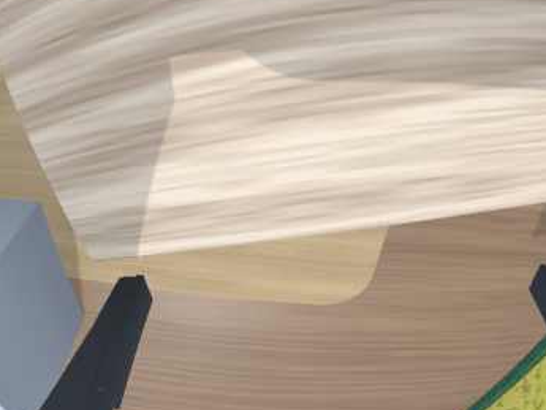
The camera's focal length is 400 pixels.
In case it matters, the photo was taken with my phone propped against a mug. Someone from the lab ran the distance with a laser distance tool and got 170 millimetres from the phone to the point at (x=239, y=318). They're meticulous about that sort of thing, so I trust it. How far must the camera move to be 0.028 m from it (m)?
0.142 m
